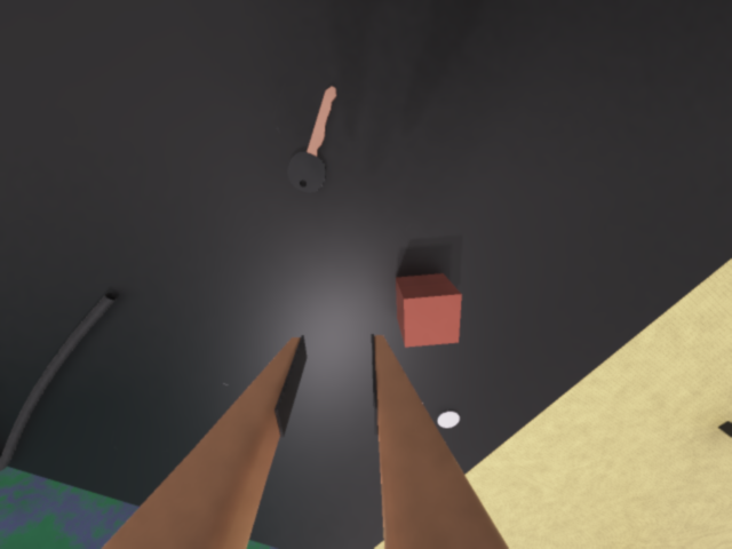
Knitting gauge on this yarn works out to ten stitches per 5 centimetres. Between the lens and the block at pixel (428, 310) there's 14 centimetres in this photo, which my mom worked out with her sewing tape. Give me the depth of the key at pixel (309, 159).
14 centimetres
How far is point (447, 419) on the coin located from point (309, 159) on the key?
22 centimetres
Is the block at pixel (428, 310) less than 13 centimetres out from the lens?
Nope
